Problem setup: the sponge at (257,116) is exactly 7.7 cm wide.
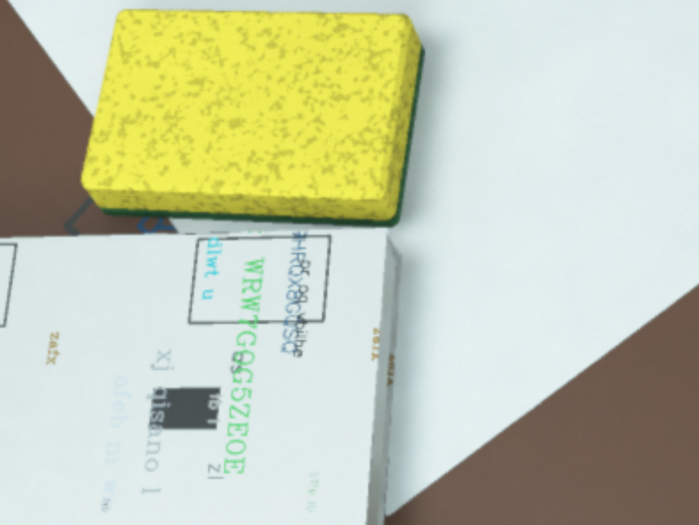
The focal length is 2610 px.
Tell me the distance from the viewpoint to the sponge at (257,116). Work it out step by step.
Physical size: about 7.7 cm, as given
Edges: (248, 221), (258, 12)
Size in pixels = sqrt((258 - 248)^2 + (221 - 12)^2) = 209 px
Depth = focal length * physical size / size in pixels = 2610 * 7.7 / 209 = 96.2 cm
